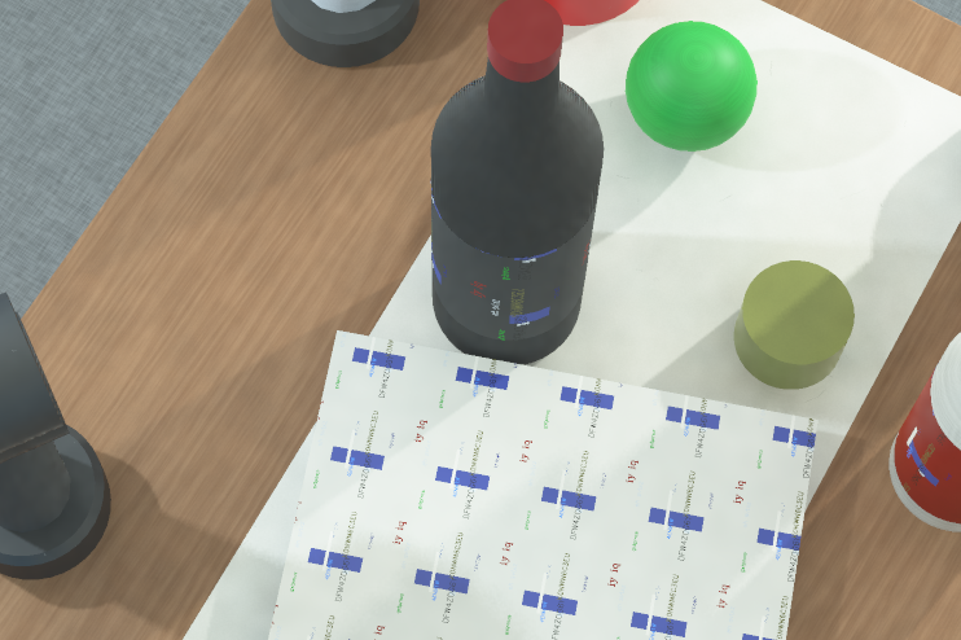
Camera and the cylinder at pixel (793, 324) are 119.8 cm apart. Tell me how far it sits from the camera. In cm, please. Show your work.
Distance from the camera = 119.8 cm (from the question)
Answer: 119.8 cm
